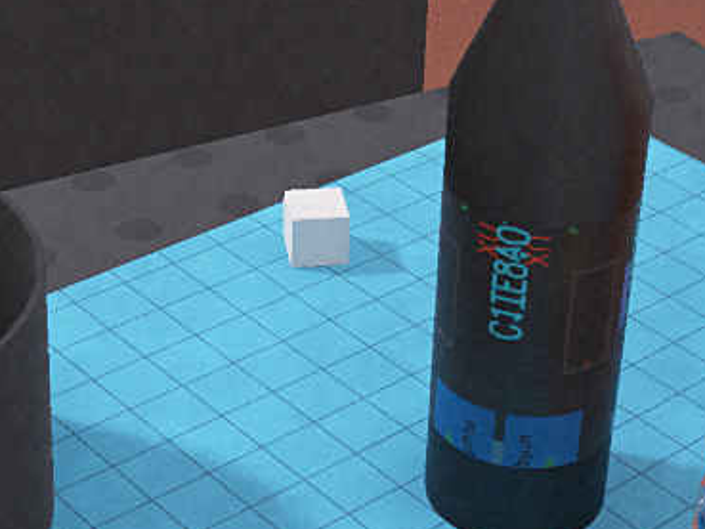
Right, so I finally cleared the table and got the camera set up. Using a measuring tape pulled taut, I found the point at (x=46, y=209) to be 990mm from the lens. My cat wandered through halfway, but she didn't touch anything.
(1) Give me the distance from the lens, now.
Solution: 990mm
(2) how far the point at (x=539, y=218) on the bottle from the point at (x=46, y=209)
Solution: ~373mm
